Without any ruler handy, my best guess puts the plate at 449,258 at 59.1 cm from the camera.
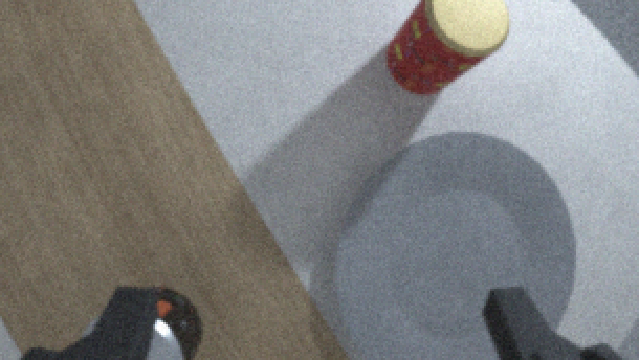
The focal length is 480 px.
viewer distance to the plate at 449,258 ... 42.1 cm.
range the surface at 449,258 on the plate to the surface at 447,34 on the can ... 20.3 cm.
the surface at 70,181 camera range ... 39 cm.
